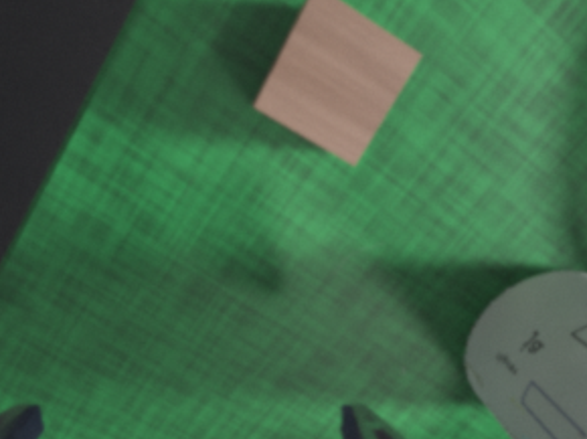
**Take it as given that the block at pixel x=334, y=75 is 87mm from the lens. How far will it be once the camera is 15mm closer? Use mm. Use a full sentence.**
Going by the figure you gave, it's 72mm.

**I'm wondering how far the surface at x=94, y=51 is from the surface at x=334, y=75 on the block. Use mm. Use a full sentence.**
In the real scene, the surface at x=334, y=75 on the block and the surface at x=94, y=51 are separated by 761mm, point to point.

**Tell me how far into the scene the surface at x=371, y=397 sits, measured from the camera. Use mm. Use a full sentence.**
The distance between the lens and the surface at x=371, y=397 is 128mm.

